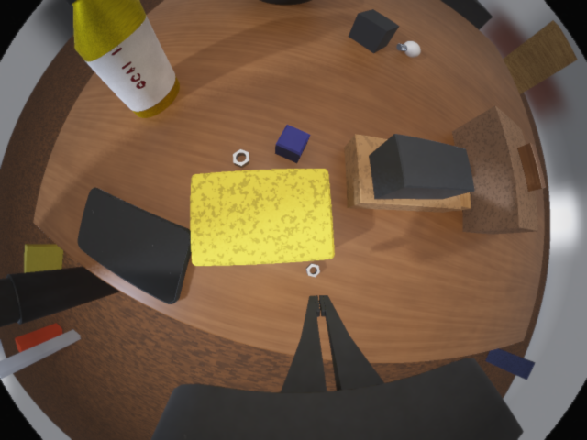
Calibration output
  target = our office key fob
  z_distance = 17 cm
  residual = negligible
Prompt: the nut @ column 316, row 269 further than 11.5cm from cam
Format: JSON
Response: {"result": true}

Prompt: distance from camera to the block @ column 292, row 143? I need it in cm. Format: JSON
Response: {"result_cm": 15.1}

